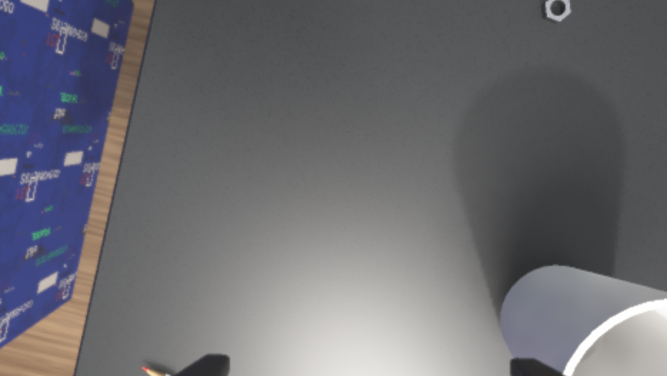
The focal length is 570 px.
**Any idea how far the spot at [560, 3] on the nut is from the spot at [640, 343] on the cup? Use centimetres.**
18.7 cm

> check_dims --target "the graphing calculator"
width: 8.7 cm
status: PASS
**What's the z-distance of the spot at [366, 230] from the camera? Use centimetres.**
32.8 cm

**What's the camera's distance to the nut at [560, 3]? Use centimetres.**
31.6 cm

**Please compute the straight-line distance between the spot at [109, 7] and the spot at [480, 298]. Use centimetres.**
75.6 cm

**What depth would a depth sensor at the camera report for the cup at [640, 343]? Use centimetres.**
30.7 cm

